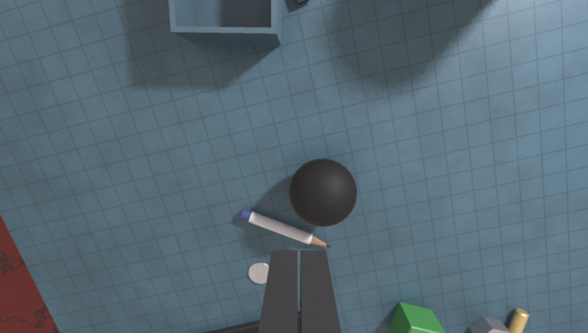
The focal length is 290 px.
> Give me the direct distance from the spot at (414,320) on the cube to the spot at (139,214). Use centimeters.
Approximately 28.4 centimeters.
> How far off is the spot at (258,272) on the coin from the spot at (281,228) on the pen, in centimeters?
I get 5.7 centimeters.
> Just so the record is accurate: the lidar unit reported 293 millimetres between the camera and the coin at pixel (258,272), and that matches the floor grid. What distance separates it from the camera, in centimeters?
The camera is 29.3 centimeters from the coin at pixel (258,272).
